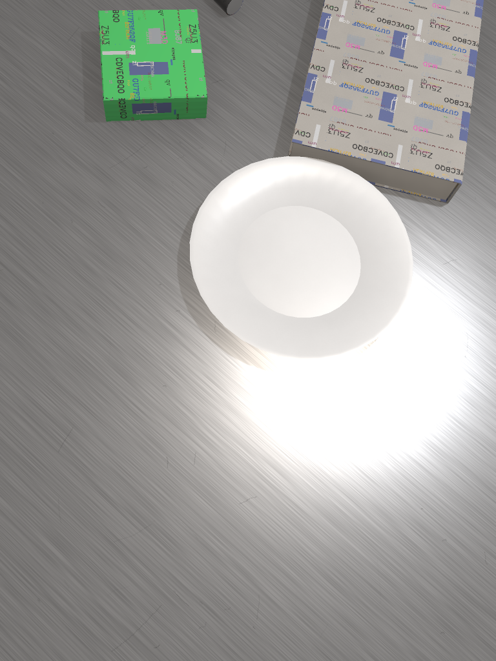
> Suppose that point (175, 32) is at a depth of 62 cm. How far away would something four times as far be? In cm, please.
248 cm
